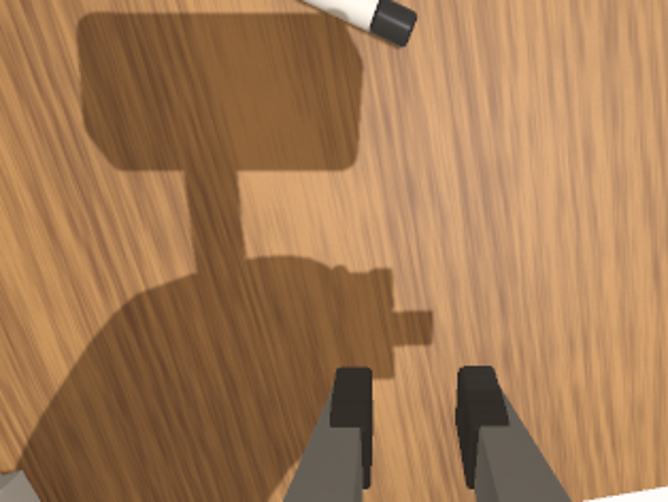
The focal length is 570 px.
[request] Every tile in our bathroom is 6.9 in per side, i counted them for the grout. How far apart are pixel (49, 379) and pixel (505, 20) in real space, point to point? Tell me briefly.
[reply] 7.3 in
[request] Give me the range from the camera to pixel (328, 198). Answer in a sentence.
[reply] It's about 7.3 in away.
